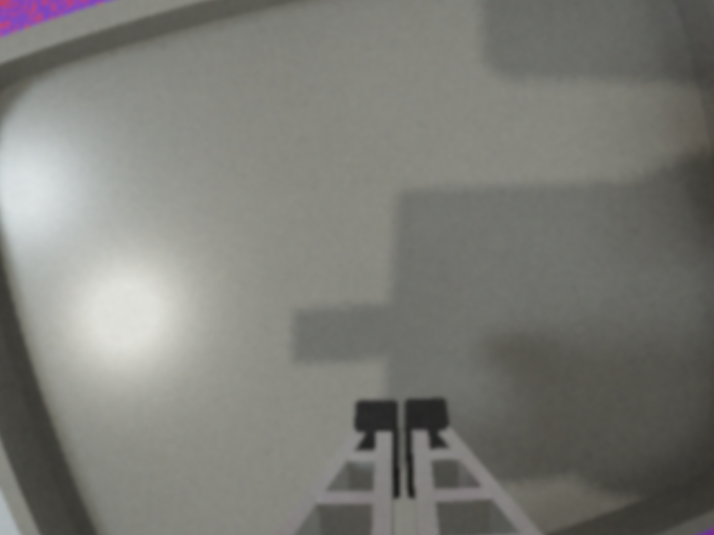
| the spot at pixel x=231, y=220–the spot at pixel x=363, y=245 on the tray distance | 30 millimeters. |
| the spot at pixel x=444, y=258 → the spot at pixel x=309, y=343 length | 37 millimeters. |
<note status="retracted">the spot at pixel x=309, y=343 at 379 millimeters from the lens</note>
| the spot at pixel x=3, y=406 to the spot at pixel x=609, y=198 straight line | 154 millimeters. |
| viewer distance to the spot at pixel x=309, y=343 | 152 millimeters. |
